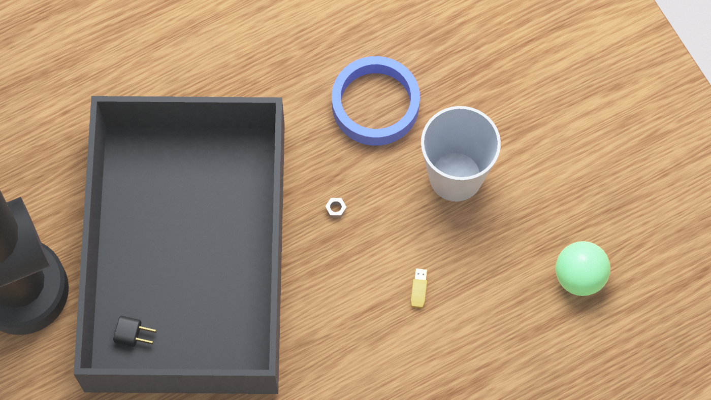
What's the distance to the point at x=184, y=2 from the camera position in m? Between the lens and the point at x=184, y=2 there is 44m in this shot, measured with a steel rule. 44m can't be right. It looks like about 2m.
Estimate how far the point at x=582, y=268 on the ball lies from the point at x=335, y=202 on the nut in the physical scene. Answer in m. 0.27m
